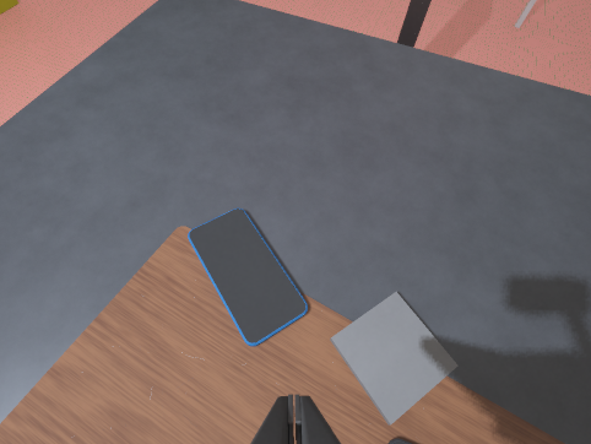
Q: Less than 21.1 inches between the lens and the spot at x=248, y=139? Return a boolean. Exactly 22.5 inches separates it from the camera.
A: False
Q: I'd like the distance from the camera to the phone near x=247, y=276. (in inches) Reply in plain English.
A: It's 17 inches away.
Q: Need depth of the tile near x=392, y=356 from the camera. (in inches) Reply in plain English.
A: It's 15.5 inches away.
